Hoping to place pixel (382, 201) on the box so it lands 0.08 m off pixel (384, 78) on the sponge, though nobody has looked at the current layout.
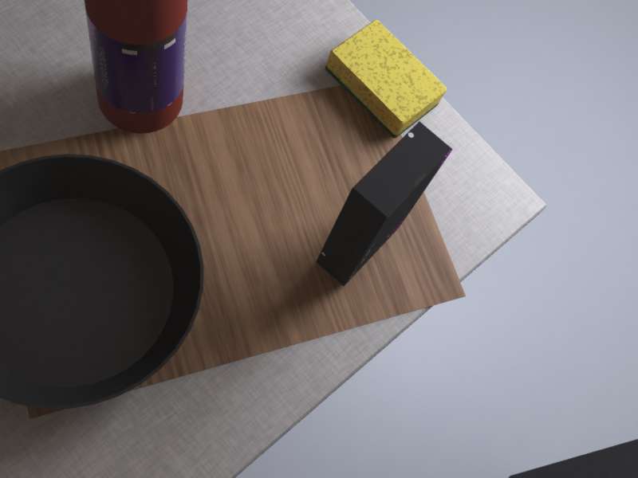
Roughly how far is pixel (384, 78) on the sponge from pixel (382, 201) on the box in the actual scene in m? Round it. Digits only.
0.26
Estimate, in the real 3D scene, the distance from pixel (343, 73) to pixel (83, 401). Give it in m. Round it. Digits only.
0.43
